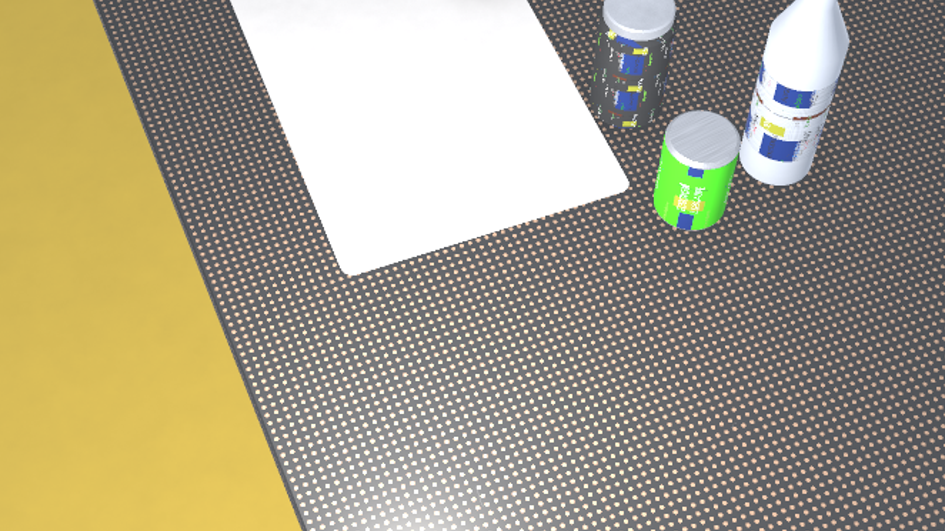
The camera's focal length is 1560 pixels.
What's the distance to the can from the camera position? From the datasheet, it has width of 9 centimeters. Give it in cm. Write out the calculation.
True size ~ 9.0 cm (from the question)
Opposite edges: (660, 163), (732, 177)
Size in the image = sqrt((732 - 660)**2 + (177 - 163)**2) = 73 px
Distance = focal length * true size / size in the image = 1560 * 9.0 / 73 = 192.3 cm
